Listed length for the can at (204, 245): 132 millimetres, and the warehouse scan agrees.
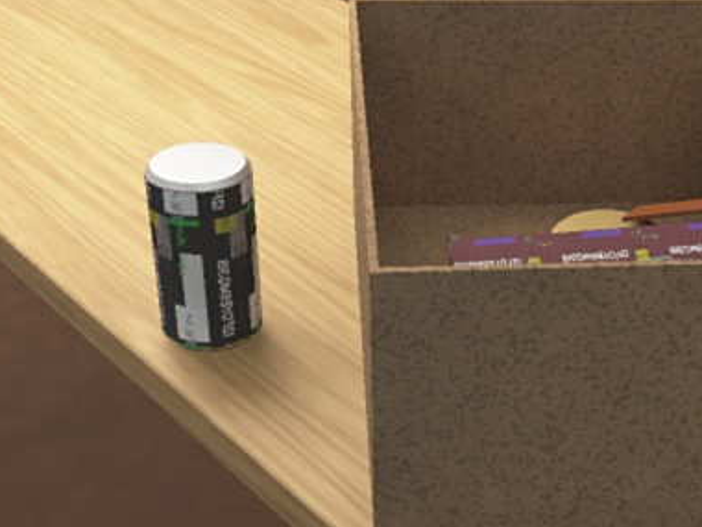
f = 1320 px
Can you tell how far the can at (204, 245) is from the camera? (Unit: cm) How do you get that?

Actual size ≈ 13.2 cm (as stated)
Edges: (196, 143), (212, 349)
Apparent size = √((212 − 196)² + (349 − 143)²) = 207 px
Depth = focal length × actual size / apparent size = 1320 × 13.2 / 207 = 84.2 cm
